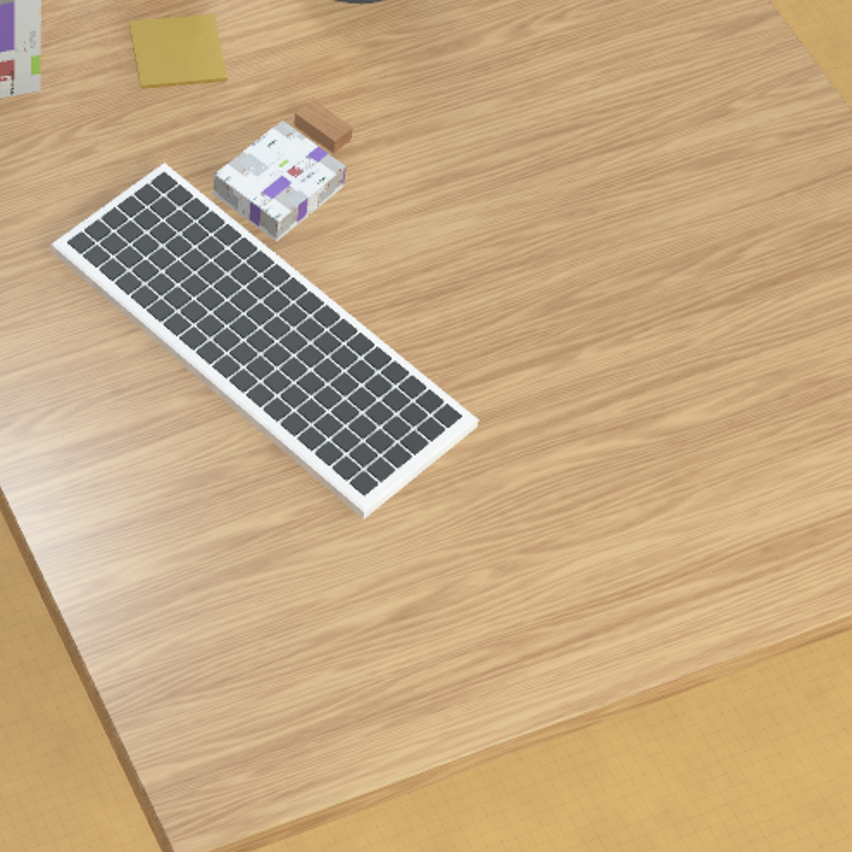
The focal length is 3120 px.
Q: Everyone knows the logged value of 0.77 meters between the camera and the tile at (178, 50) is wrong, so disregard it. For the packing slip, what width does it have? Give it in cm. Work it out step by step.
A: Distance: about 272.4 cm
Edge pixels: (135, 55), (220, 47)
Size in the image = sqrt((220 - 135)^2 + (55 - 47)^2) = 85 px
True size = distance * size in the image / focal length = 272.4 * 85 / 3120 = 7.4 cm
